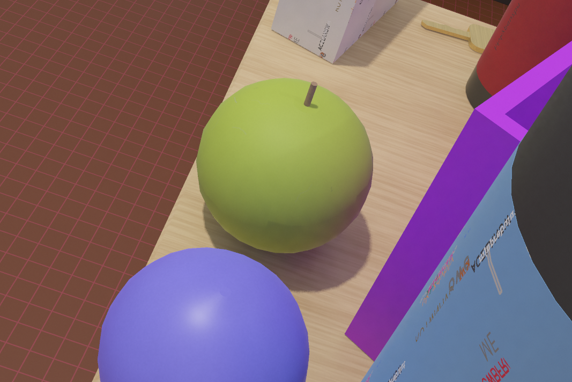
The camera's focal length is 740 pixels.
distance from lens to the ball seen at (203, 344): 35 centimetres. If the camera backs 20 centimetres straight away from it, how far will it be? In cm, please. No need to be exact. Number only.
55
